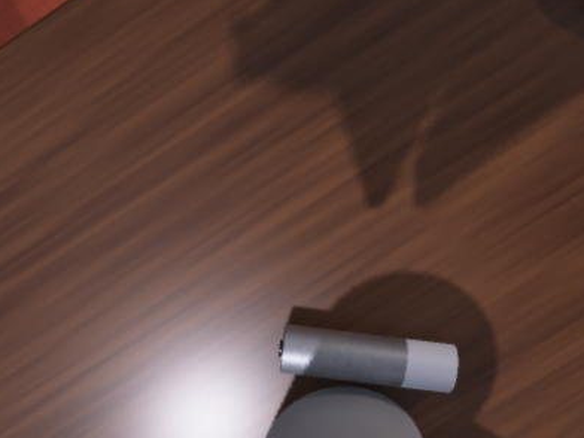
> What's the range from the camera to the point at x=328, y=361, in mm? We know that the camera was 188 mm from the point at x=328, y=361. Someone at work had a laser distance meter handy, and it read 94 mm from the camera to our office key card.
188 mm
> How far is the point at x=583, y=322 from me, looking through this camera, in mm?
around 201 mm
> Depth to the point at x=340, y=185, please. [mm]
around 199 mm
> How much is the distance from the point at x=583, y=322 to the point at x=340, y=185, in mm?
around 95 mm
